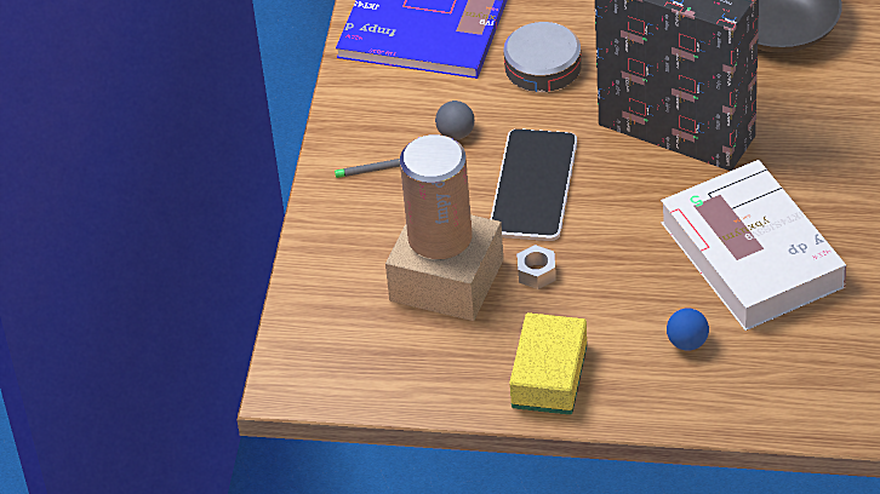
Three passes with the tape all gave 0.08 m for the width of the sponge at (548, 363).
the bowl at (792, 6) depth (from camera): 3.85 m
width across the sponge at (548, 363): 0.08 m
